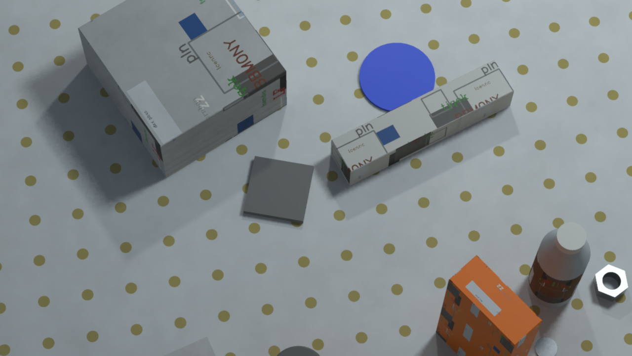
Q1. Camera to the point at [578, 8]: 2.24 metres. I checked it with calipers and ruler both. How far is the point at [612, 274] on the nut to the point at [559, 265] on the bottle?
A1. 0.15 metres

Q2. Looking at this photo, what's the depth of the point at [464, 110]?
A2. 2.13 metres

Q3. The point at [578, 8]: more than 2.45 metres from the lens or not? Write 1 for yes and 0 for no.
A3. 0

